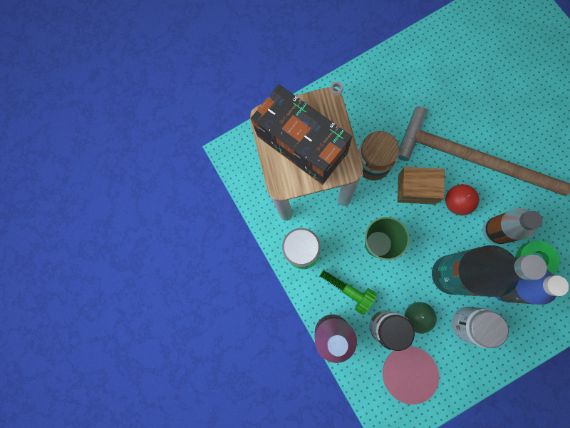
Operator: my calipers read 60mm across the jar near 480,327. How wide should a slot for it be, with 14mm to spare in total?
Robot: 74mm.
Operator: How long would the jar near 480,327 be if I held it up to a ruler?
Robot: 98mm.
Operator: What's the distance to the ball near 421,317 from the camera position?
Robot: 731mm.
